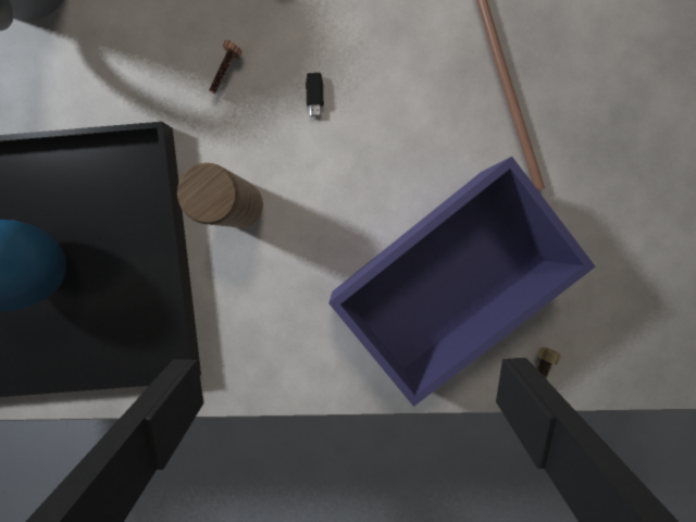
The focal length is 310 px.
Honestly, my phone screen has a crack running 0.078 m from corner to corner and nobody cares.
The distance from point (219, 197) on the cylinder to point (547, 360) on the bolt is 0.24 m.
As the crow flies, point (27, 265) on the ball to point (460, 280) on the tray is 0.27 m.
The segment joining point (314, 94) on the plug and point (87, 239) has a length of 0.19 m.
